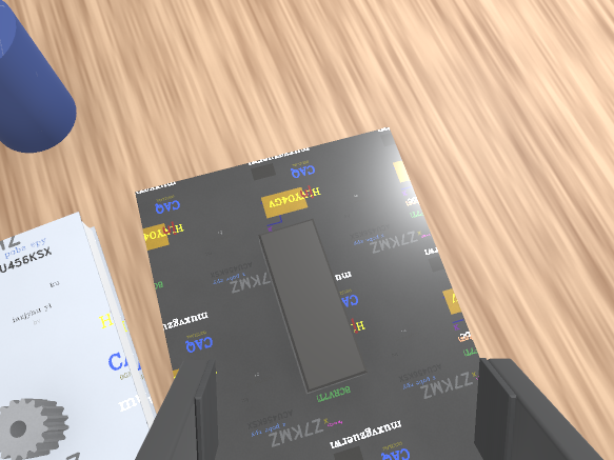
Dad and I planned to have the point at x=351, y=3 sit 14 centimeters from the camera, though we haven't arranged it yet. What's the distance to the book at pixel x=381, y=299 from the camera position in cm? 26 centimeters
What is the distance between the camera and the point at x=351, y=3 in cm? 33 centimeters
